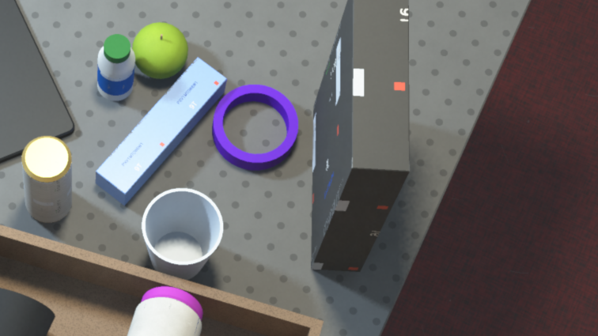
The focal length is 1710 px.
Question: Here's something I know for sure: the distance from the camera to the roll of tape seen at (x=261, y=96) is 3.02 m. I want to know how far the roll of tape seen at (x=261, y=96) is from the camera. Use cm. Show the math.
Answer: Depth ≈ 302.0 cm (as stated)
No estimate is needed, so the answer is 302.0 cm.
